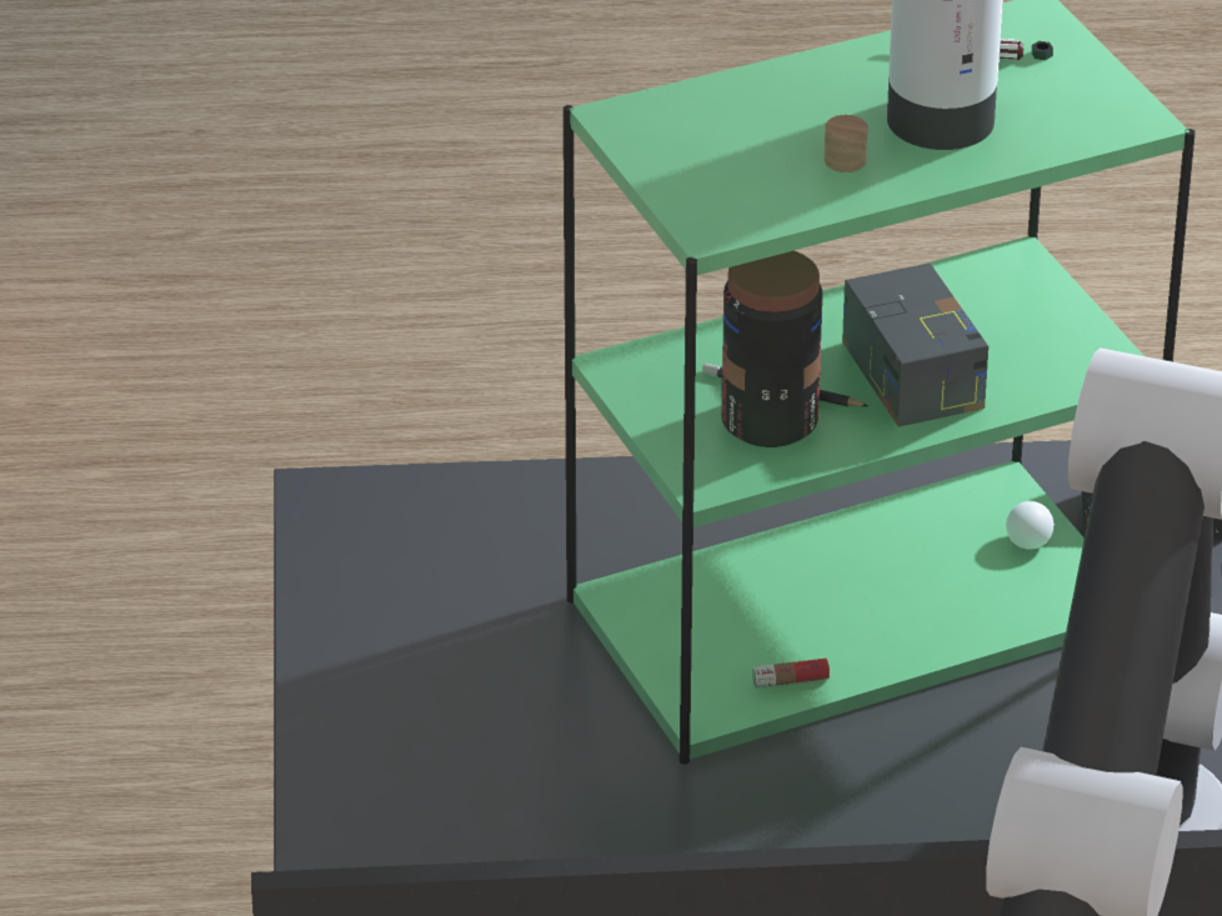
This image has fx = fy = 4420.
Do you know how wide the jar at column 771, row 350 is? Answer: Somewhere near 0.3 ft.
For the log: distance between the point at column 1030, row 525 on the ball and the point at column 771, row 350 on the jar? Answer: My estimate is 1.4 ft.
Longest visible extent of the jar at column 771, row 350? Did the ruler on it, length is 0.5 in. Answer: I think there's been a mix-up: it looks like 0.5 ft, not 0.5 in.
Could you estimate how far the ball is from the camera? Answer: Roughly 12.9 ft.
